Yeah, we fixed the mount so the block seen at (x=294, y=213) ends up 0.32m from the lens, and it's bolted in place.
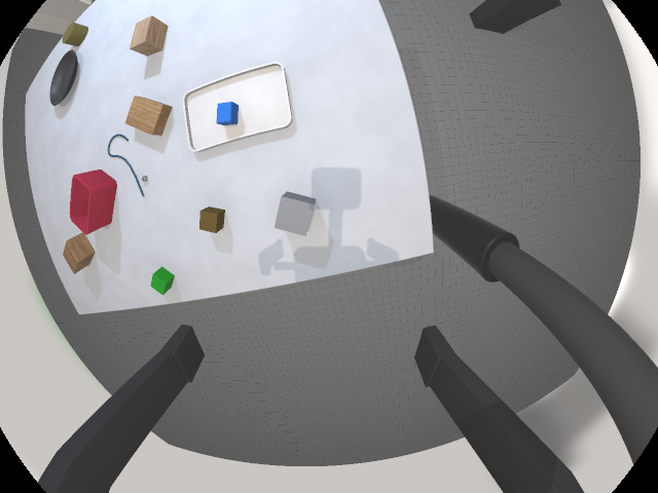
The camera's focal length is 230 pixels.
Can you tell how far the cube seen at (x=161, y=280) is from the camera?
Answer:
around 0.378m
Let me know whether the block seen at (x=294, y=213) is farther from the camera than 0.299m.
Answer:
yes
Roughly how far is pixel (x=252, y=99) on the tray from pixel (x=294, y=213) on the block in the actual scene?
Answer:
around 0.194m
